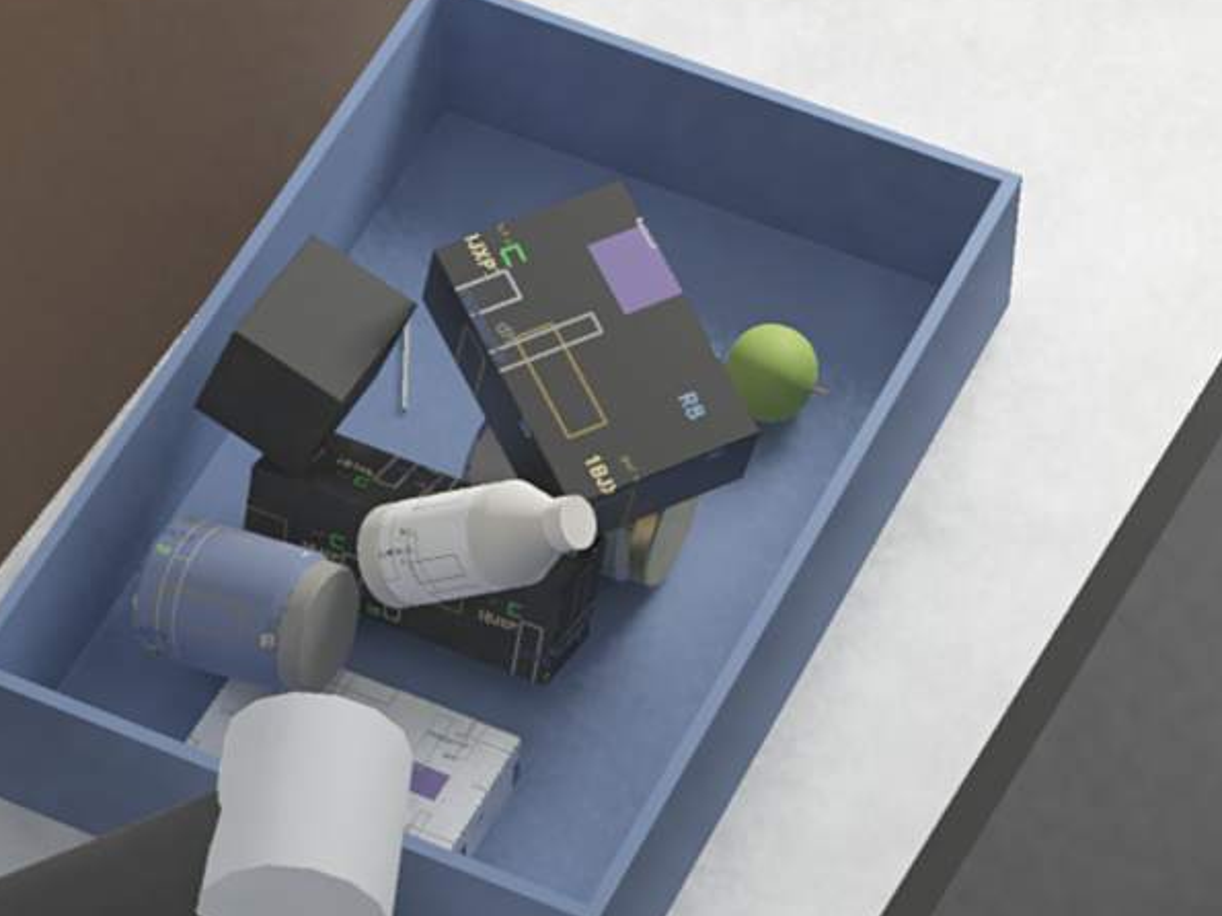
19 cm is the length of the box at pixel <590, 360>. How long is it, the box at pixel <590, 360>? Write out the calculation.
Real size ≈ 19.0 cm, as given
Answer: 19.0 cm
